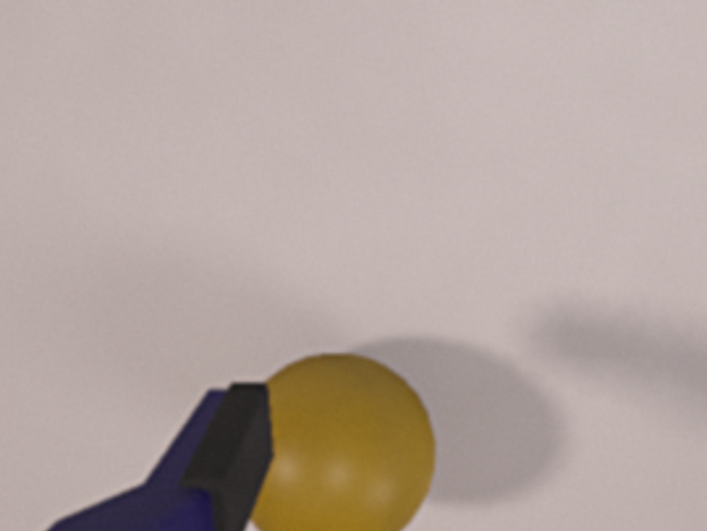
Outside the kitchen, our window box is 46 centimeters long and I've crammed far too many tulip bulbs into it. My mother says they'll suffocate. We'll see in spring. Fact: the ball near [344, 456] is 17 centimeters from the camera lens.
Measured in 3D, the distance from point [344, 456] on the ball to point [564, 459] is 5 centimeters.
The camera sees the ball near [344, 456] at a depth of 17 centimeters.
